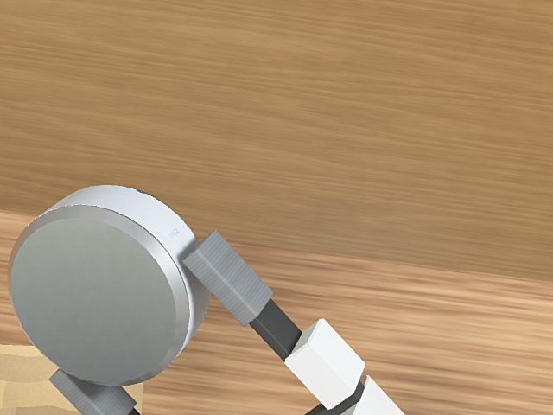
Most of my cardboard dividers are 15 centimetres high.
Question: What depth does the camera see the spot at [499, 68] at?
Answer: About 153 centimetres.

